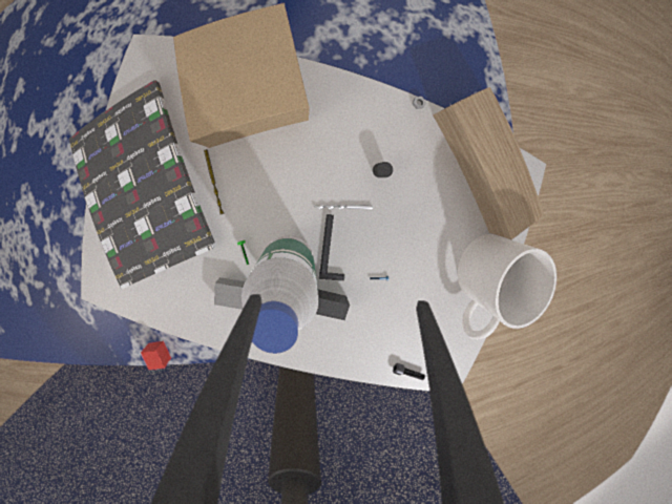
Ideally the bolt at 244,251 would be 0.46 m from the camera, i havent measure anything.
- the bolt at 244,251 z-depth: 0.32 m
